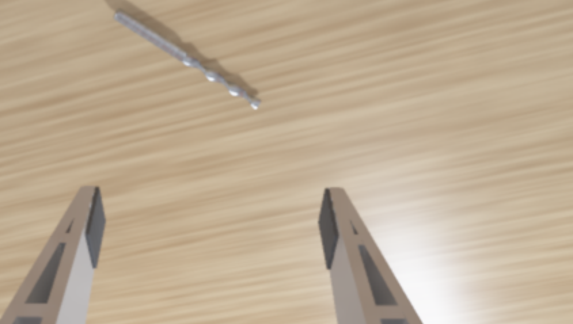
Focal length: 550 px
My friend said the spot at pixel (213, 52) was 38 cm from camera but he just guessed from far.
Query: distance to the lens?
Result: around 21.4 cm
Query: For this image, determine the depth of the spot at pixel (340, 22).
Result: around 21.2 cm
